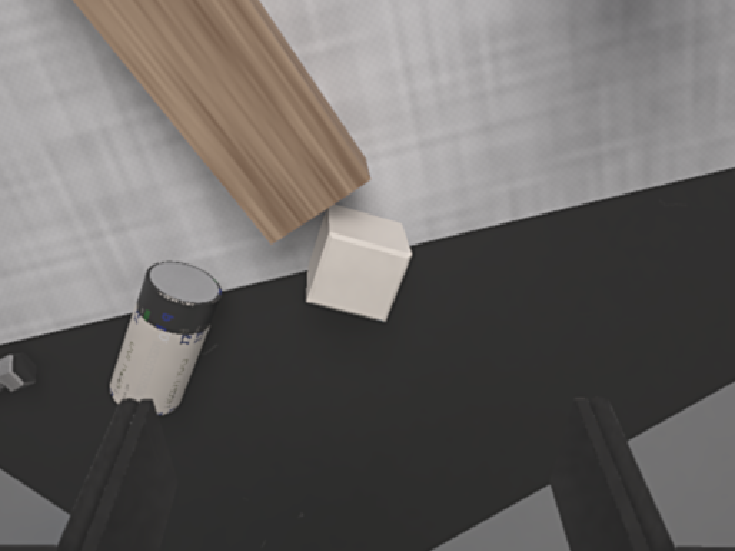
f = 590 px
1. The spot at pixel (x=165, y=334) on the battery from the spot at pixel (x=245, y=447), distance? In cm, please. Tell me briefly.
They're about 8.2 cm apart.
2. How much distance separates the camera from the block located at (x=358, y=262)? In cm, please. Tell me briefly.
Roughly 18.4 cm from the viewpoint.
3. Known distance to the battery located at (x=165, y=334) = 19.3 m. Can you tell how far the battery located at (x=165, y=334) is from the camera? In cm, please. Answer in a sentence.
It looks closer to 19.3 cm, so I'd double-check that 19.3 m.
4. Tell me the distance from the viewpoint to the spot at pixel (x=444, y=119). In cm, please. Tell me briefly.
About 19.3 cm.
